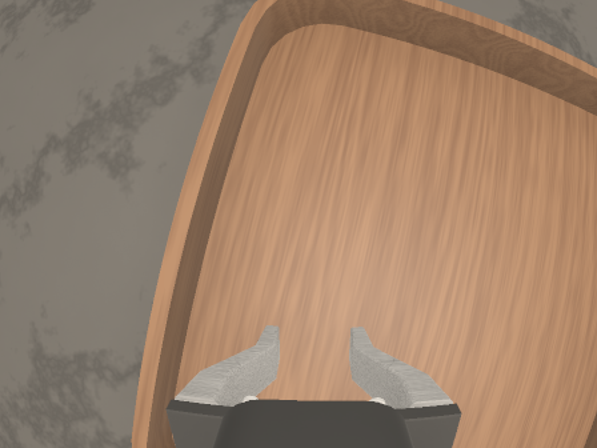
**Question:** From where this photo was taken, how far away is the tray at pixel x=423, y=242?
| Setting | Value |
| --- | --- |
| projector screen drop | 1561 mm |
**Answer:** The tray at pixel x=423, y=242 sits about 170 mm away.

